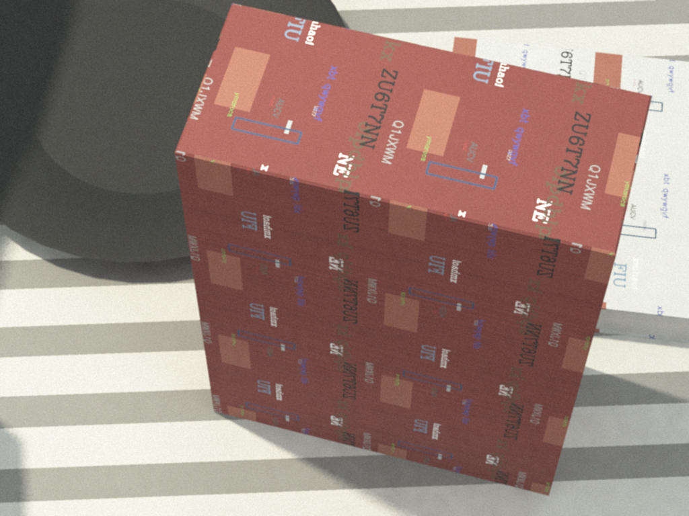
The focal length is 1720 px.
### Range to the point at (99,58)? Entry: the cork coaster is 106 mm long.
Roughly 844 mm.

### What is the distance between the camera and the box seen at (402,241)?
The camera is 584 mm from the box seen at (402,241).

